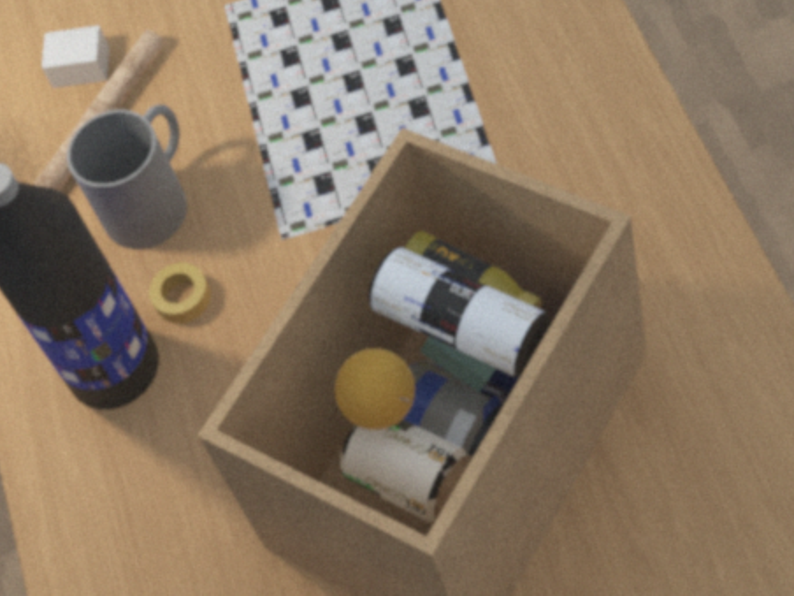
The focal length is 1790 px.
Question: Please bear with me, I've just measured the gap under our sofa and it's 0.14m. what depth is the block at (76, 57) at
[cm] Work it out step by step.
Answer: Actual span ≈ 6.5 cm
Edge pixels: (43, 61), (108, 52)
Span in pixels = √((108 - 43)² + (61 - 52)²) = 66 px
Distance = focal length · actual span / span in pixels = 1790 · 6.5 / 66 = 176.3 cm
